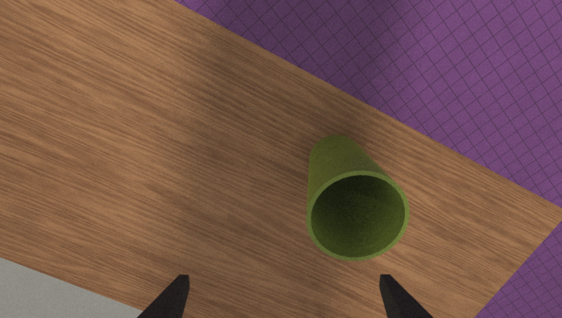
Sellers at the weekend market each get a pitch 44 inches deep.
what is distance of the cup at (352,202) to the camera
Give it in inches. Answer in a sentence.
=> The cup at (352,202) sits 12.4 inches from the camera.
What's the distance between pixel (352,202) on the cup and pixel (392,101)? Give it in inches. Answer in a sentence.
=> The segment joining pixel (352,202) on the cup and pixel (392,101) has a length of 3.6 inches.
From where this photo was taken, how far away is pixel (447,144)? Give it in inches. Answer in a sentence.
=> The camera is separated from pixel (447,144) by 13.3 inches.
